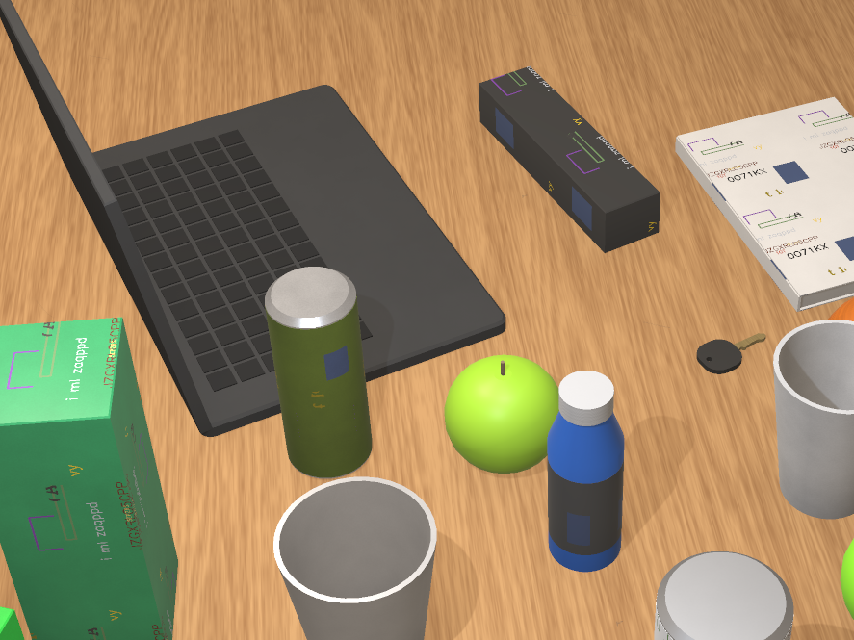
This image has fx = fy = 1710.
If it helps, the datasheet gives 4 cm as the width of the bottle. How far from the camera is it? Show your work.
True size = 4.0 cm (as stated)
Edges: (548, 471), (623, 471)
Size in pixels = 623 - 548 = 75 px
Distance from the camera = focal length · true size / size in pixels = 1710 · 4.0 / 75 = 91.2 cm
